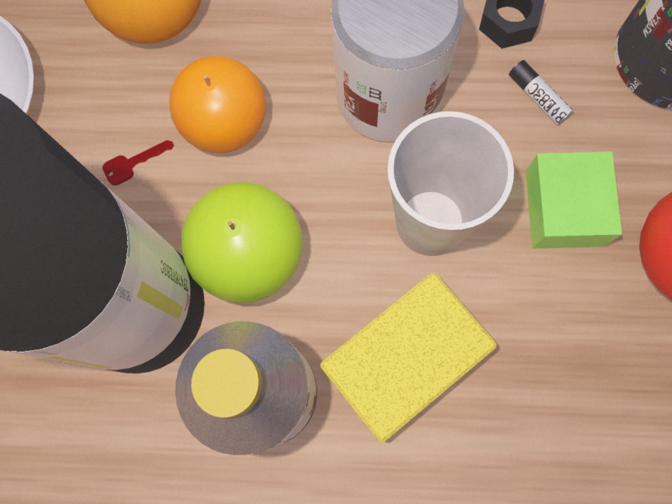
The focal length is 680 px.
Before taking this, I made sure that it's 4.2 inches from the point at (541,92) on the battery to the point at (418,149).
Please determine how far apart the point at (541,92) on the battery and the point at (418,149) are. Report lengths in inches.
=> It comes to 4.2 inches.
